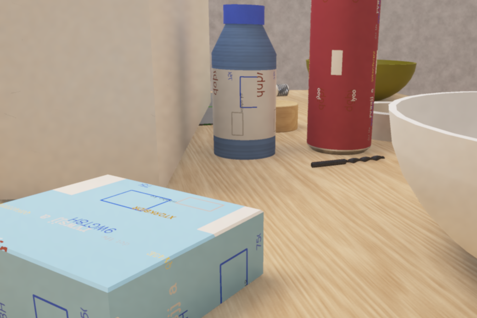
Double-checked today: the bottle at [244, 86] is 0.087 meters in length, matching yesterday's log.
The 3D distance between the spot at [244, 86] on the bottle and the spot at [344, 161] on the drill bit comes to 0.072 meters.
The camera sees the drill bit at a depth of 0.281 meters.
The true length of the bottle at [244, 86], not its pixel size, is 0.087 meters.
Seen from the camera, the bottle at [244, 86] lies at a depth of 0.276 meters.
